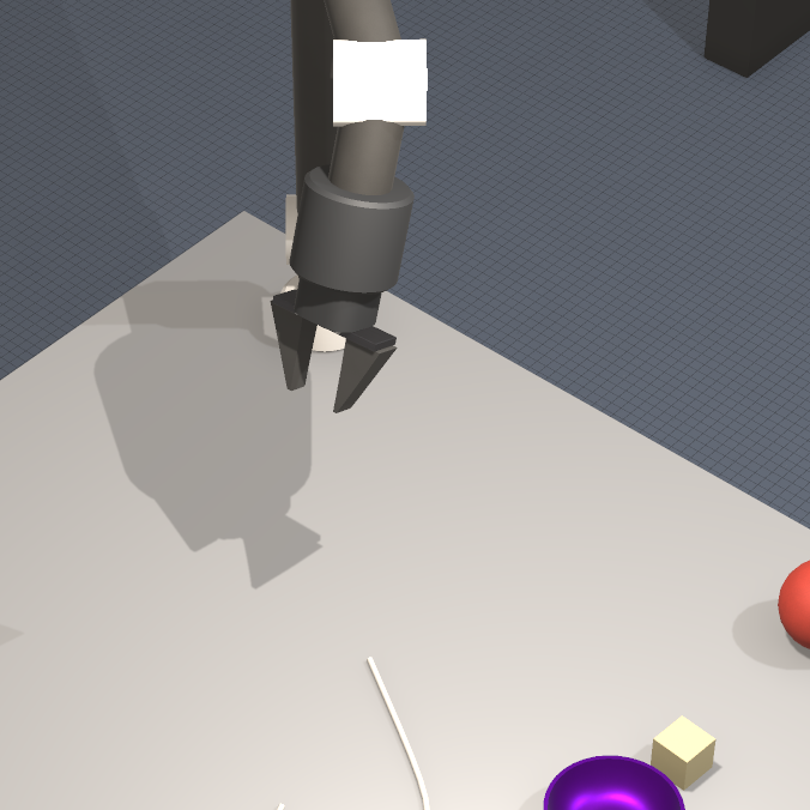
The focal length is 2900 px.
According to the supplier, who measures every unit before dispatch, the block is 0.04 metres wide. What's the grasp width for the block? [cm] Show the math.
True span = 4.0 cm (as stated)
Answer: 4.0 cm
